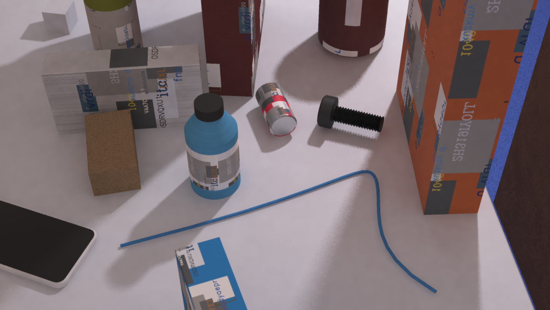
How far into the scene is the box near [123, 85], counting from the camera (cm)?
87
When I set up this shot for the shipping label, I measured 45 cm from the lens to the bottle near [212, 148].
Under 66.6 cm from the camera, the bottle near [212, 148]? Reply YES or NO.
YES
